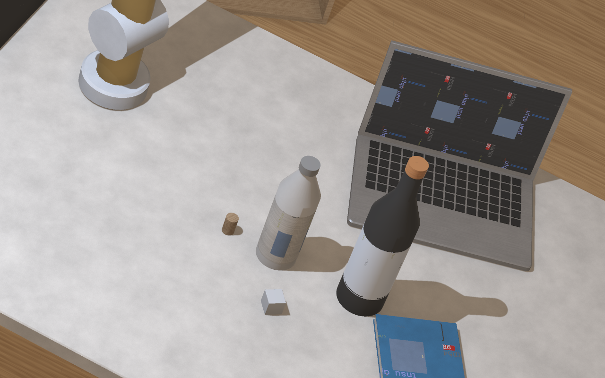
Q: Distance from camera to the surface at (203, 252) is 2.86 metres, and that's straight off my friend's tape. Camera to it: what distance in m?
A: 2.86m.
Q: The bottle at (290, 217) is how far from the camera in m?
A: Around 2.79m.
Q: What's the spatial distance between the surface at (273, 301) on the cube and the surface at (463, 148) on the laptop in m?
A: Around 0.51m.
